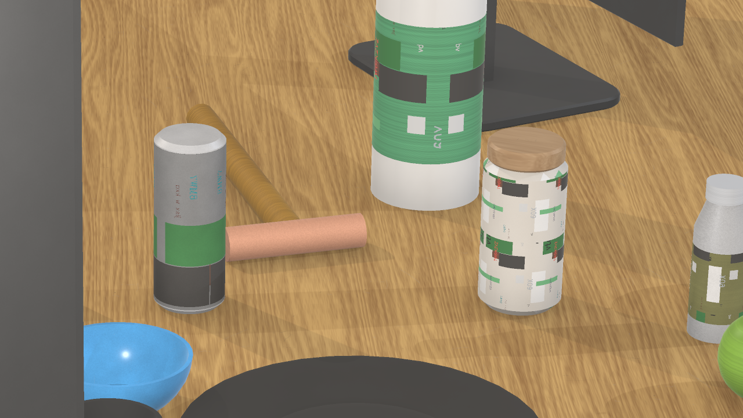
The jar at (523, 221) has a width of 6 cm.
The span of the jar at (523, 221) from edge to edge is 6 cm.
